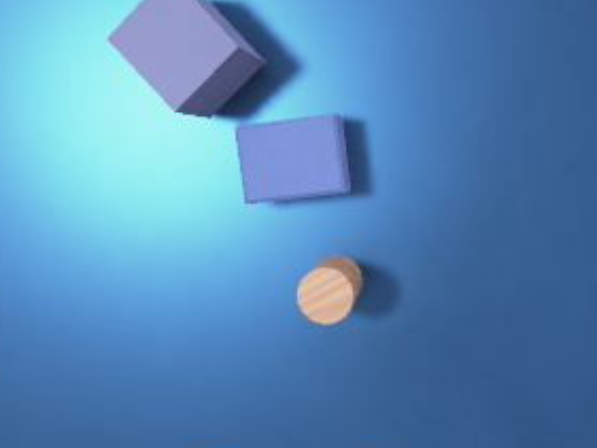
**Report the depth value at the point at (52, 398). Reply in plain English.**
13.4 inches, roughly.

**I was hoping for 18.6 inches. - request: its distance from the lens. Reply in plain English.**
It's 13.4 inches away.

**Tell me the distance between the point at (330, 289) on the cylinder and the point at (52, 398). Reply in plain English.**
I'd say 5.5 inches.

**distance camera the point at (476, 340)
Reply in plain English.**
The depth is 12.1 inches.

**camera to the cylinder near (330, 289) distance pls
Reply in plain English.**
It's 11 inches away.

